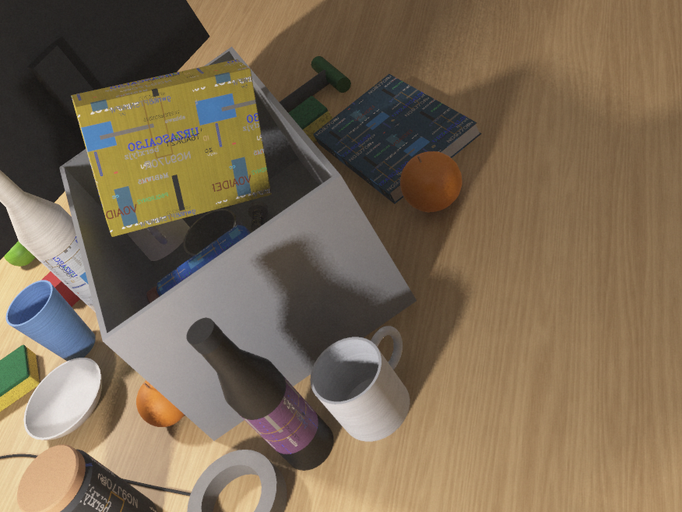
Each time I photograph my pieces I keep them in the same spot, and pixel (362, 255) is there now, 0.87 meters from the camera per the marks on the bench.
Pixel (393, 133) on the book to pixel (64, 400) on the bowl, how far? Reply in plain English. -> I get 0.611 meters.
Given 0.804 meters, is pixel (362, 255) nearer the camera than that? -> Nope.
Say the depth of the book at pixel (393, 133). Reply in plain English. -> That's 1.14 meters.
